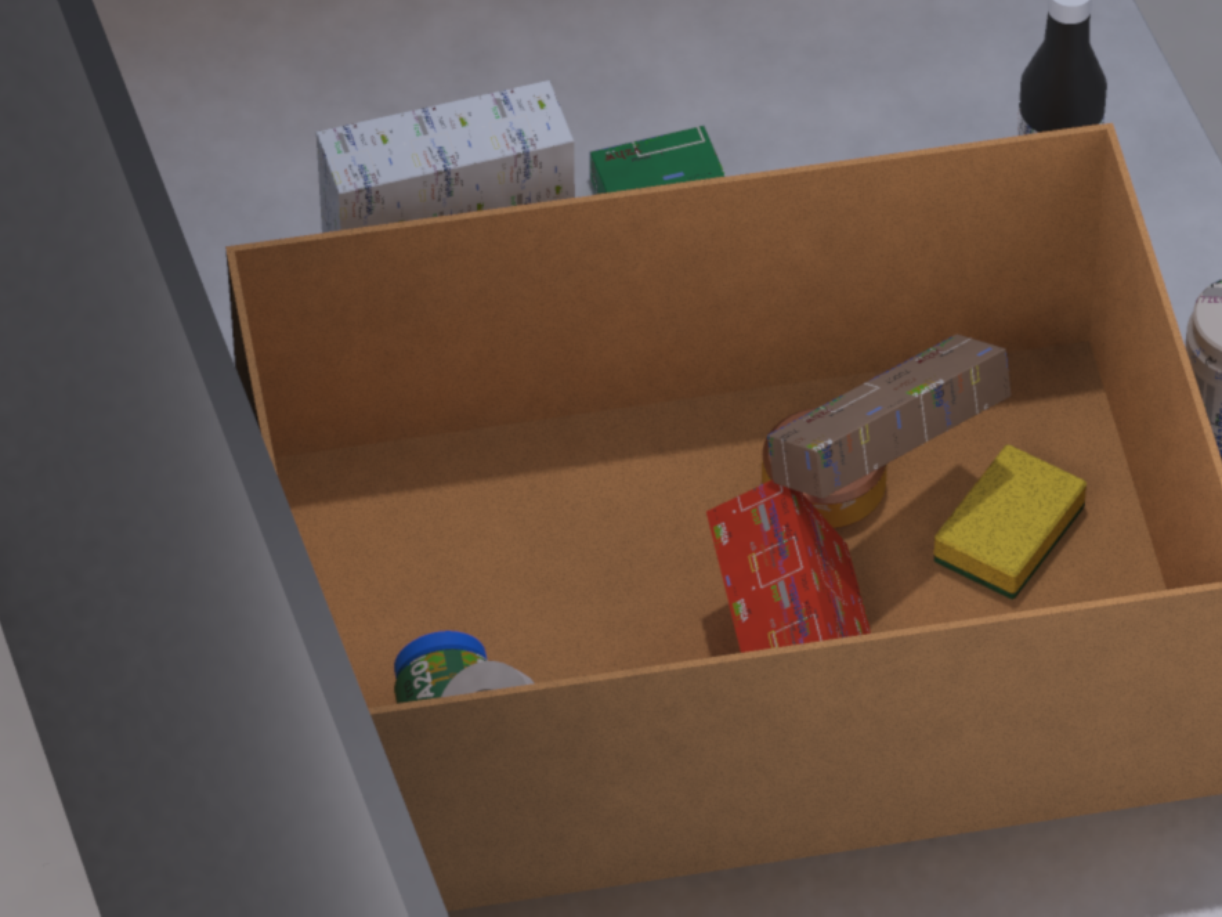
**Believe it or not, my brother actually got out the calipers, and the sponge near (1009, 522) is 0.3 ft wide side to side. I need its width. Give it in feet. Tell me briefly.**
According to the information above, 0.3 ft.

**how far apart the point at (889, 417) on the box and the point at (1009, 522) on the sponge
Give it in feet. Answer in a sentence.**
I get 0.6 ft.

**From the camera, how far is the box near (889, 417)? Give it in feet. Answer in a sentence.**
The depth is 17.8 ft.

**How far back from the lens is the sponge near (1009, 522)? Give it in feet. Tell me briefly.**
18.2 ft.

